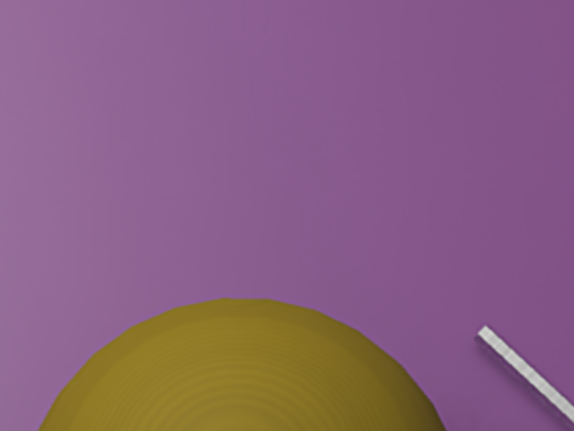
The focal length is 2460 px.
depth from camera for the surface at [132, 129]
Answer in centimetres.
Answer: 35.9
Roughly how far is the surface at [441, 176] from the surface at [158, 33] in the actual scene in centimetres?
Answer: 4.7
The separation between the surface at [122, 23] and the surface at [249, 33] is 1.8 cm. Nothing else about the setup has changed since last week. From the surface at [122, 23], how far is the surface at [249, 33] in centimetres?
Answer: 1.8
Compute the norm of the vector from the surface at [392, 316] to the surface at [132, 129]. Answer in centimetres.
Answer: 4.5
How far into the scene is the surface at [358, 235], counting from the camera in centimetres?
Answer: 33.6
